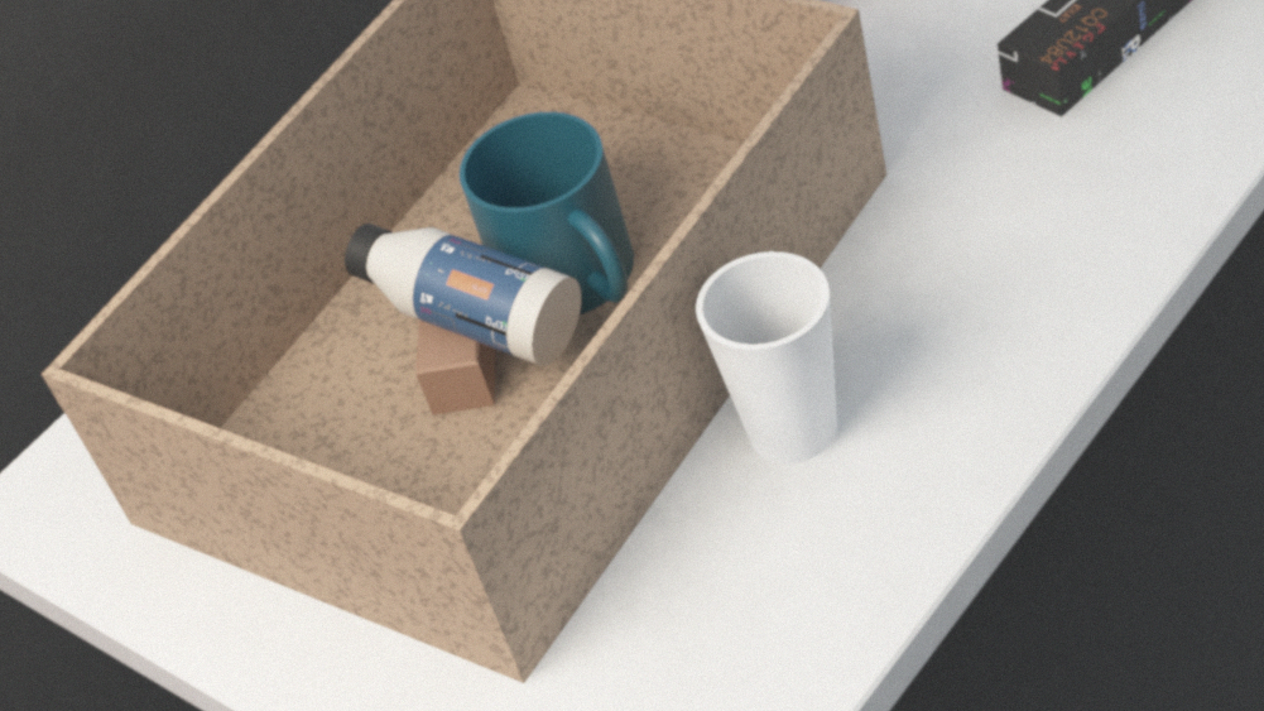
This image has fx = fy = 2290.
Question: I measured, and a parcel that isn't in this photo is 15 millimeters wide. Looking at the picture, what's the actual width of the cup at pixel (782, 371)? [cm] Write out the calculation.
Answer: Distance from the camera ≈ 111.7 cm
Endpoints: (725, 379), (831, 334)
Size in pixels = √((831 − 725)² + (379 − 334)²) = 115 px
True size = distance from the camera × size in pixels ÷ focal length = 111.7 × 115 ÷ 2290 = 5.6 cm
